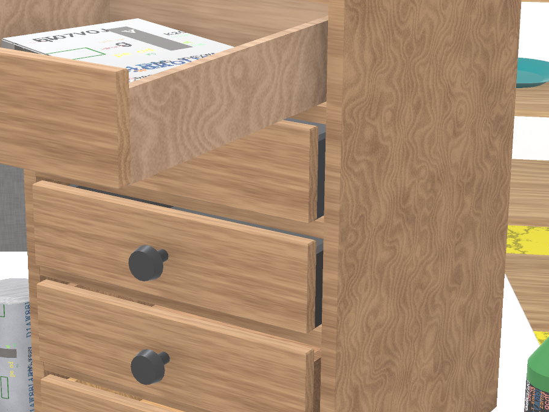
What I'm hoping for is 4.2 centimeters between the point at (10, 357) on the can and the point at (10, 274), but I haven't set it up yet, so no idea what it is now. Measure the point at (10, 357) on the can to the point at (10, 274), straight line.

~41.1 centimeters

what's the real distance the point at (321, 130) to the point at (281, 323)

~24.3 centimeters

